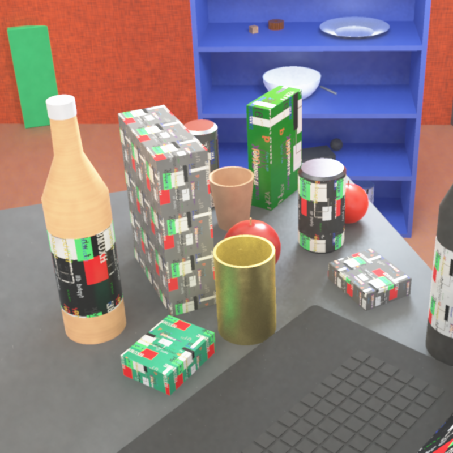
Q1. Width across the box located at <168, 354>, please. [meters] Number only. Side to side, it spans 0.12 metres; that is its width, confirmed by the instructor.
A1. 0.12

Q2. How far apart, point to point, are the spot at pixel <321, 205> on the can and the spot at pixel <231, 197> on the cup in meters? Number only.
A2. 0.181

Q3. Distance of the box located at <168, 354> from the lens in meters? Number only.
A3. 1.153

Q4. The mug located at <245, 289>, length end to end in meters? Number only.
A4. 0.168

